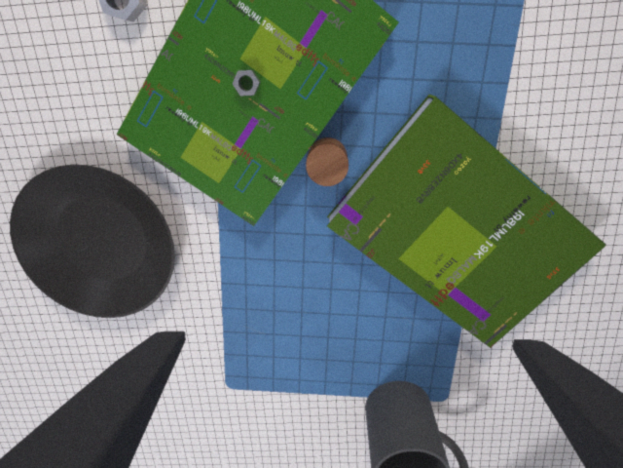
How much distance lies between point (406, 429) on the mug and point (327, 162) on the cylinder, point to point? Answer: 27.3 centimeters
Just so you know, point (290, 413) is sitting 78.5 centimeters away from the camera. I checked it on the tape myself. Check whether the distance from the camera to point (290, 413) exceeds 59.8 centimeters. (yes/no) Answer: Yes
